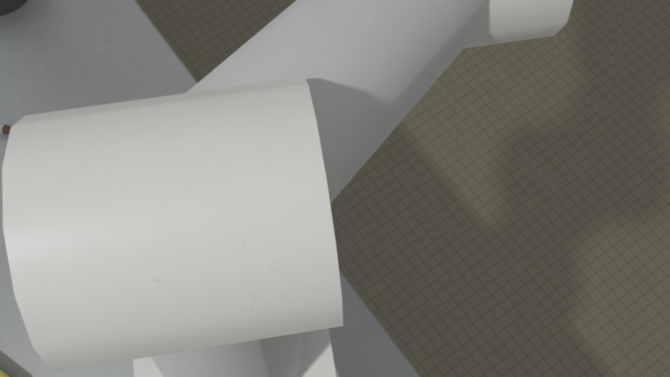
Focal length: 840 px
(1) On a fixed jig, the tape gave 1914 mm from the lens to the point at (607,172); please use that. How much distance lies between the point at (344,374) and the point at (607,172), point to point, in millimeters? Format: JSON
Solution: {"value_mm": 1229}
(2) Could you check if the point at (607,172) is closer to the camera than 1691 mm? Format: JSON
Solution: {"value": false}
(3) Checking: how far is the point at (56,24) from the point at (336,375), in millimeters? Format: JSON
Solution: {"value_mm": 556}
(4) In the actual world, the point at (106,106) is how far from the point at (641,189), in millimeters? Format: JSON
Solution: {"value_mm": 1690}
